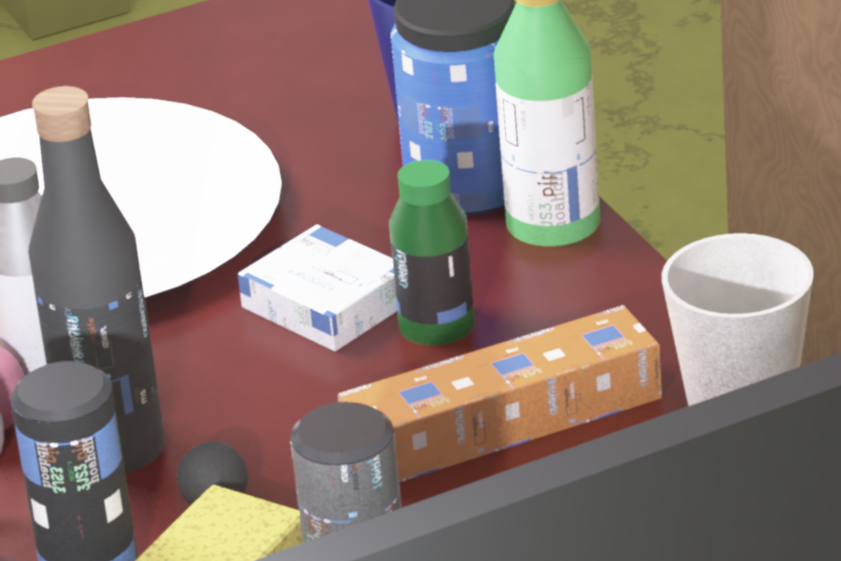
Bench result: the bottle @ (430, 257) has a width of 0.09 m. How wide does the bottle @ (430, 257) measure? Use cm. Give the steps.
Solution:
Actual size = 9.0 cm, as given
So the width is 9.0 cm.
